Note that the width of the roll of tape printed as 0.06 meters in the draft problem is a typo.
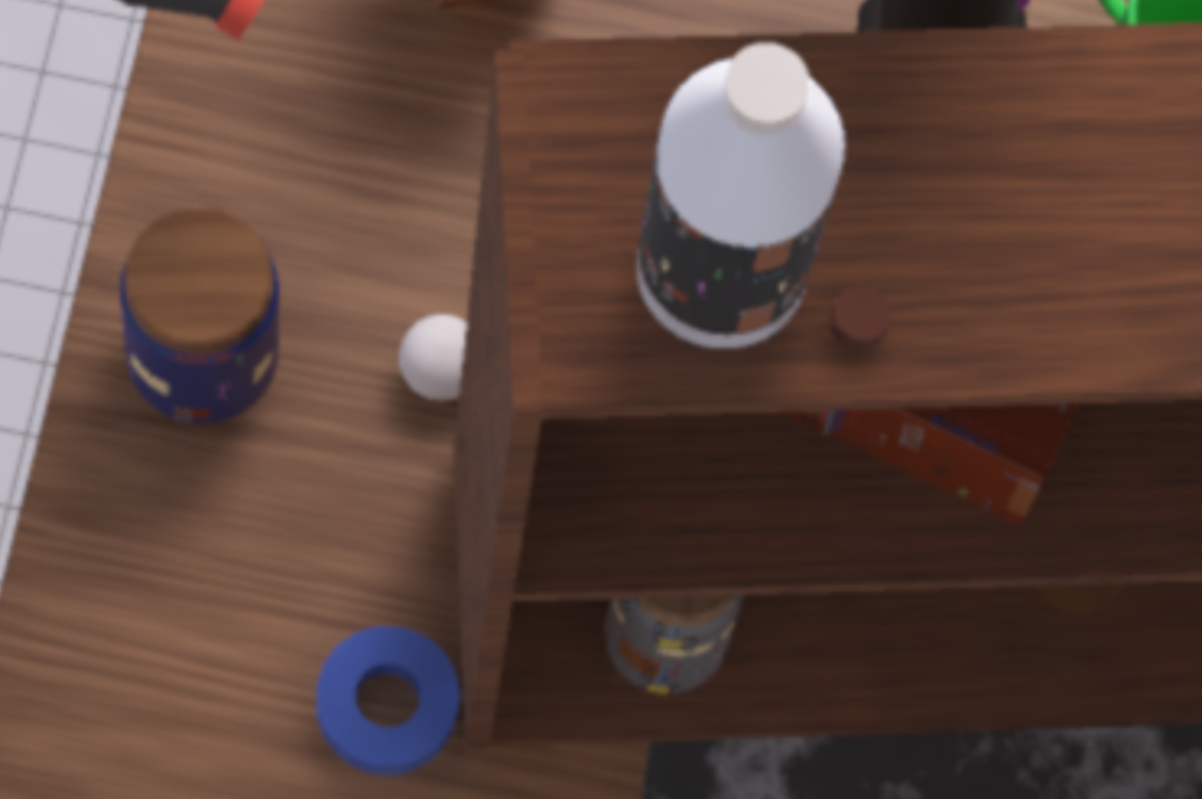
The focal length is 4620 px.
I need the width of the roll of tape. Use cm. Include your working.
Distance from the camera ≈ 225.0 cm
Edges: (316, 701), (456, 701)
Size in the image = 456 − 316 = 140 px
Physical size = distance from the camera × size in the image ÷ focal length = 225.0 × 140 ÷ 4620 = 6.8 cm
